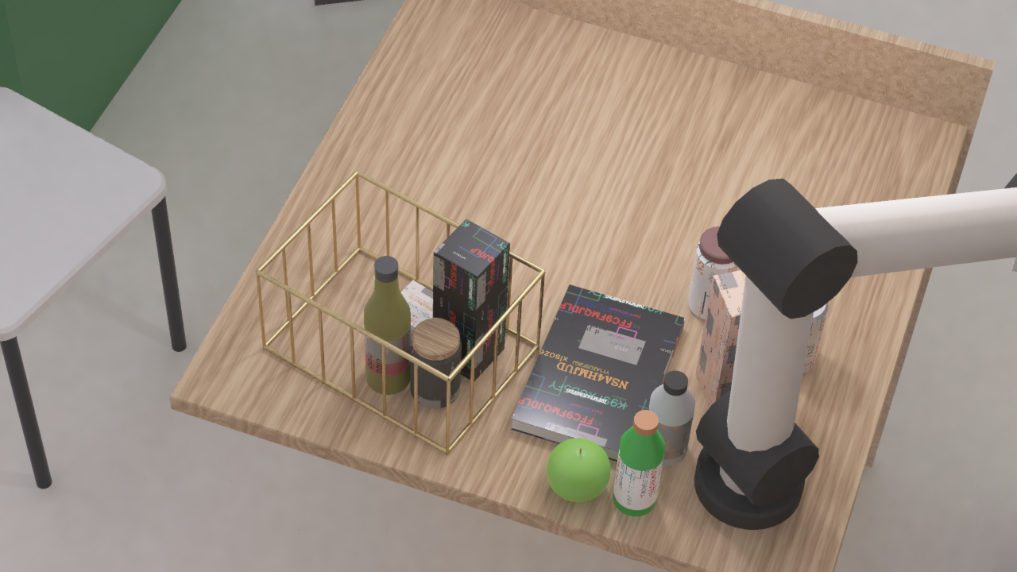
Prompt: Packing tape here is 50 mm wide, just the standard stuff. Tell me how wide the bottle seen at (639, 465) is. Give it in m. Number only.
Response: 0.05

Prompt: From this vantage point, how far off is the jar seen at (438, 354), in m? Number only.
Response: 2.57

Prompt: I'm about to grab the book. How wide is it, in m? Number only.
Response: 0.16

